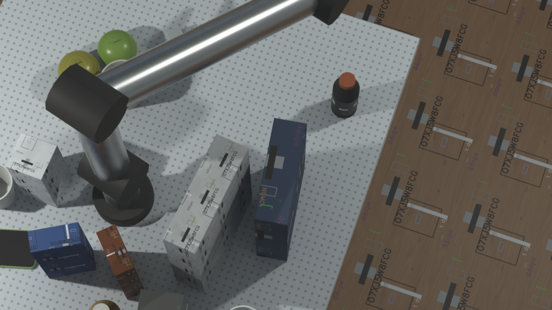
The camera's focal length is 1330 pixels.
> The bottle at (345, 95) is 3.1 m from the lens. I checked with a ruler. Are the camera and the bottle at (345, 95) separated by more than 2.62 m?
yes
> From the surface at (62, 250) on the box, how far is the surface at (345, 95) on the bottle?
around 0.75 m
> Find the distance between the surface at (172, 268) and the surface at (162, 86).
around 0.54 m
